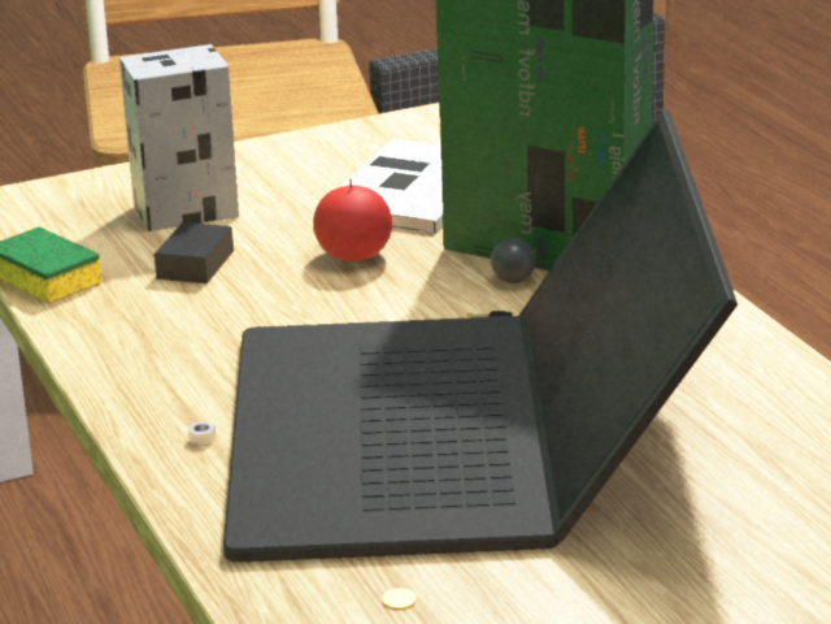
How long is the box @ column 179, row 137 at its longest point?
Around 16 cm.
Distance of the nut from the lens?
Around 175 cm.
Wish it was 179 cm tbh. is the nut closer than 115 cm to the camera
No.
